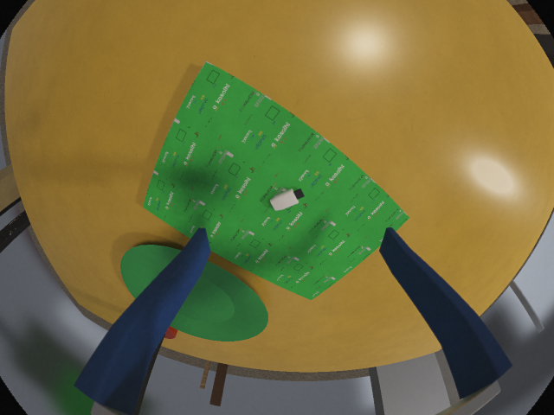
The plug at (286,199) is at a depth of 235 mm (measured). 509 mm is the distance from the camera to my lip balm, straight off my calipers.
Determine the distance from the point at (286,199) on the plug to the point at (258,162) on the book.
Roughly 53 mm.

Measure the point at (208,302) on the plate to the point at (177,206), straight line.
Roughly 235 mm.

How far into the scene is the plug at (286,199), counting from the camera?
235 mm.

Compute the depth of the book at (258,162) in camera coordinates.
Roughly 224 mm.

